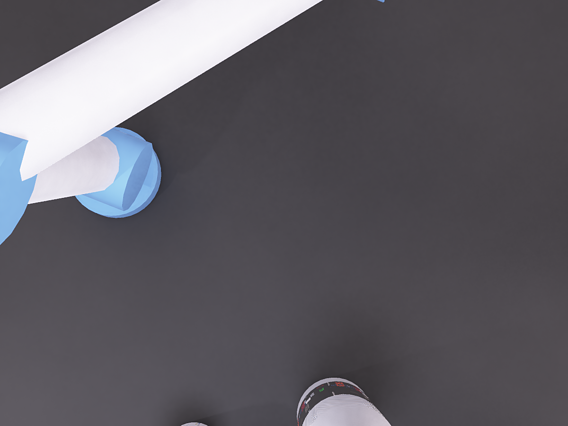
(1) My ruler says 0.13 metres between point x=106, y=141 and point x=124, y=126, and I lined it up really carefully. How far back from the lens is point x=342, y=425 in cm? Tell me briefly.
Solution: 60.3 centimeters from the camera.
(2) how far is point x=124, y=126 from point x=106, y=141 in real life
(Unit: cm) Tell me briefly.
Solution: I'll go with the given 13 centimeters.
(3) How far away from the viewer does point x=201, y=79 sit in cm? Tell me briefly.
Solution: The camera is 85.6 centimeters from point x=201, y=79.
